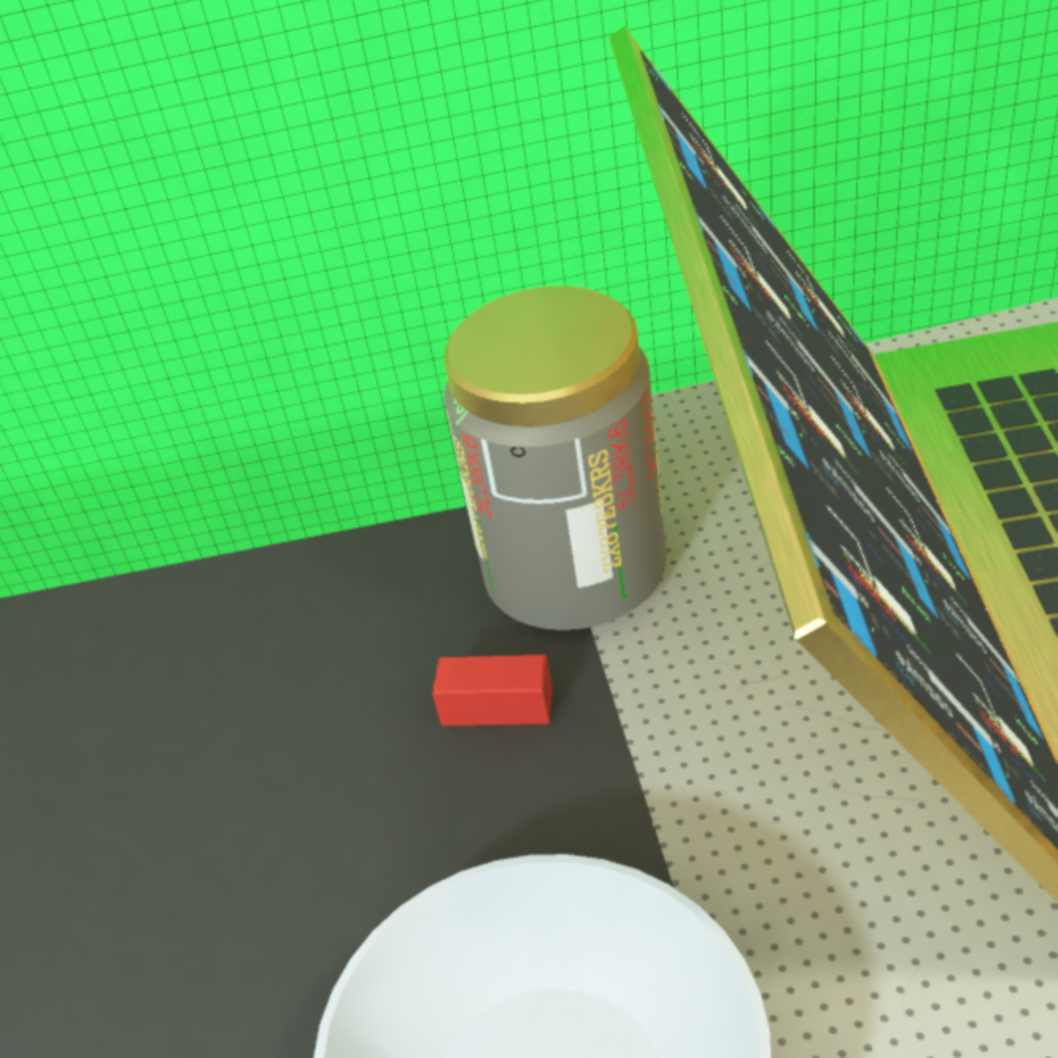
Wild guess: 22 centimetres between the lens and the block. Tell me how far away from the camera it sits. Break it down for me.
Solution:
Real size ≈ 2.7 cm
Opposite edges: (491, 657), (493, 724)
Size in the image = √((493 - 491)² + (724 - 657)²) = 67 px
Focal length ≈ 1380 px
Depth = focal length · real size / size in the image = 1380 · 2.7 / 67 = 55.6 cm
